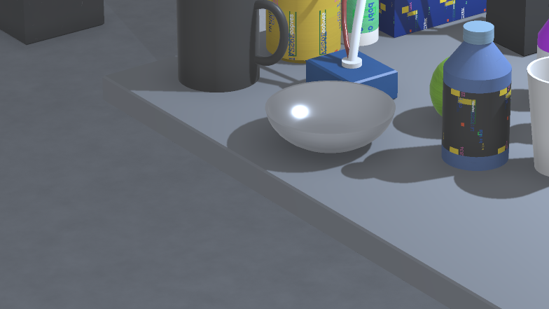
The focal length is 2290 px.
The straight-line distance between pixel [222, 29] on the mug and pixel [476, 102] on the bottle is 0.32 m.
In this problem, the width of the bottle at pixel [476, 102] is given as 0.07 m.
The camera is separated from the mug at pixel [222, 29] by 2.52 m.
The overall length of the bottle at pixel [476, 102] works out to 0.16 m.
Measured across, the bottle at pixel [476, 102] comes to 0.07 m.
